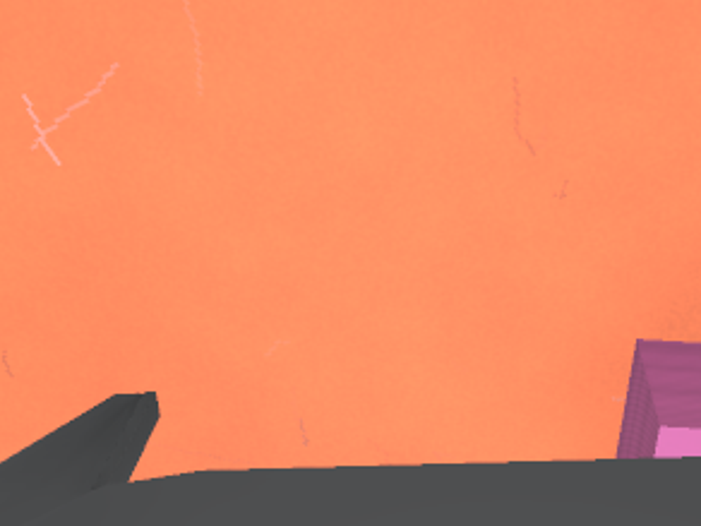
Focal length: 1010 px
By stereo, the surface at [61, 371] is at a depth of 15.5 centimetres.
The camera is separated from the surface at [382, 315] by 14.5 centimetres.
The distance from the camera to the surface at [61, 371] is 15.5 centimetres.
